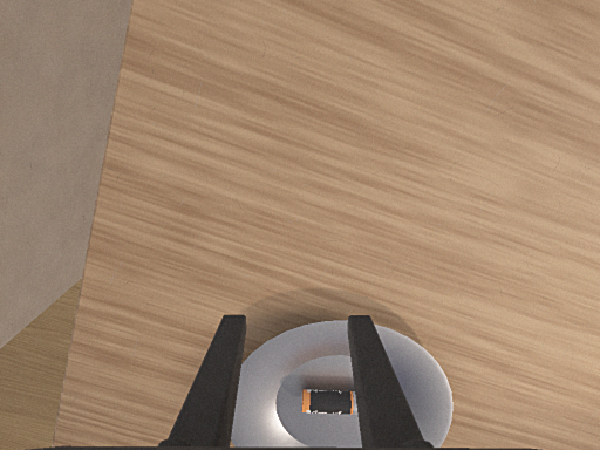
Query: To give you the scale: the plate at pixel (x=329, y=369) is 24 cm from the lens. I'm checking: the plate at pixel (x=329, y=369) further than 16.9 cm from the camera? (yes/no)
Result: Yes
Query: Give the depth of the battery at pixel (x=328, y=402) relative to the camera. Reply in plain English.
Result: The camera sees the battery at pixel (x=328, y=402) at a depth of 23.4 cm.
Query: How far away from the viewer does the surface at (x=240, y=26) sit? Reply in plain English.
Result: In camera coordinates, the surface at (x=240, y=26) has a depth of 17.9 cm.
